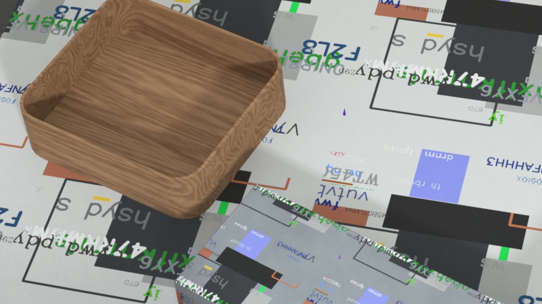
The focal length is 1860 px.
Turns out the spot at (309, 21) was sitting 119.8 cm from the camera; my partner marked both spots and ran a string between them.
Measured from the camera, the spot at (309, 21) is 119.8 cm away.
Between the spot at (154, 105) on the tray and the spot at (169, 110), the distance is 1 cm.
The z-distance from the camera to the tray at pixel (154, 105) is 115.9 cm.
